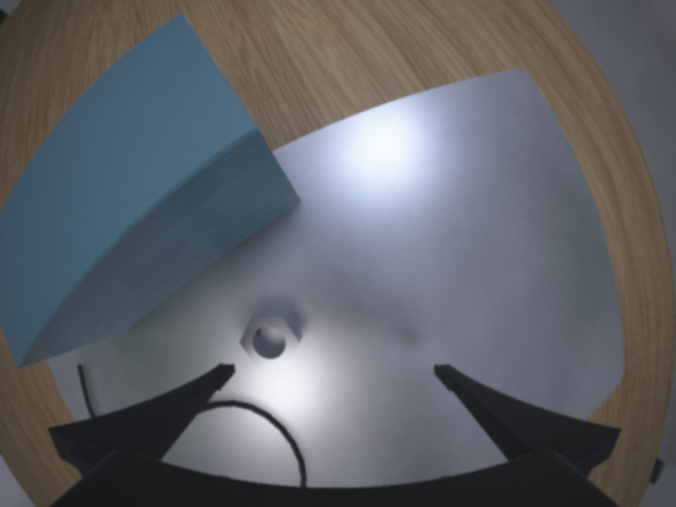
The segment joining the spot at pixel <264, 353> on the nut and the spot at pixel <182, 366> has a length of 5.7 cm.
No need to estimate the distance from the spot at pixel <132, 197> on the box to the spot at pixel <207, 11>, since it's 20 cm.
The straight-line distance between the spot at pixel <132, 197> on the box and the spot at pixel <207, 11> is 20 cm.
